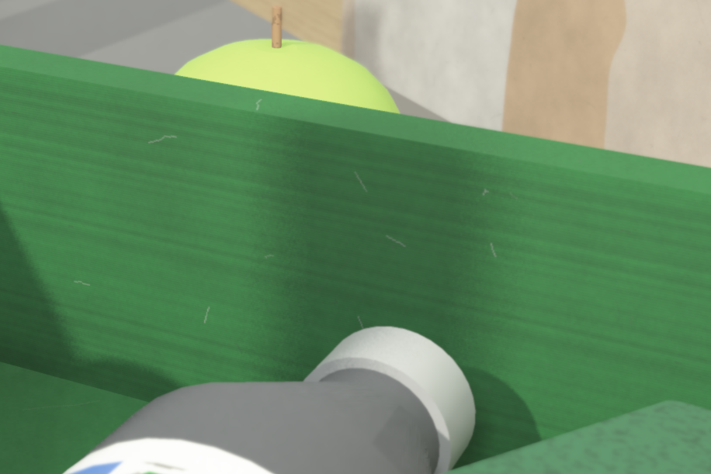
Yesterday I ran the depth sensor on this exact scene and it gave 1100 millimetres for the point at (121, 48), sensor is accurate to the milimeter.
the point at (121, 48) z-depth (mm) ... 1100
